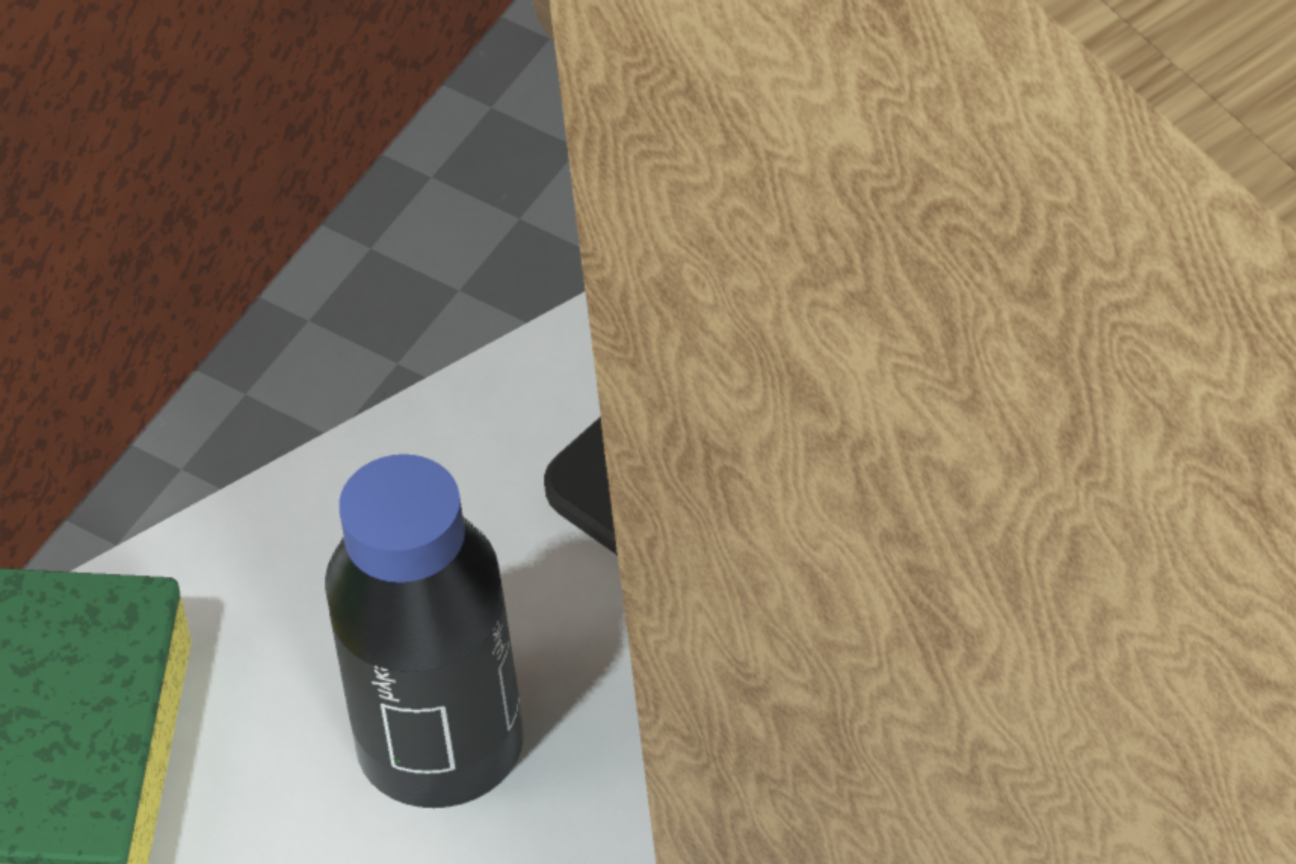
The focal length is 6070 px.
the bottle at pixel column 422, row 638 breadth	0.04 m
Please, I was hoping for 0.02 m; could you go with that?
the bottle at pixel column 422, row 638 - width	0.04 m
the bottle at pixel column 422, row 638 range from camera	1.51 m
